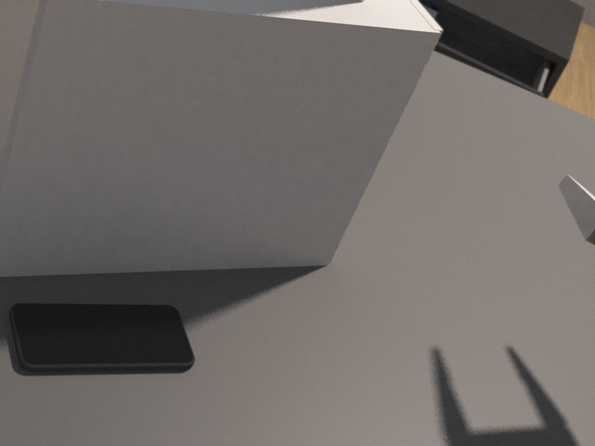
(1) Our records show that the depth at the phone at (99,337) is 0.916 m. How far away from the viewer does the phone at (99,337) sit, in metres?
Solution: 0.916 m
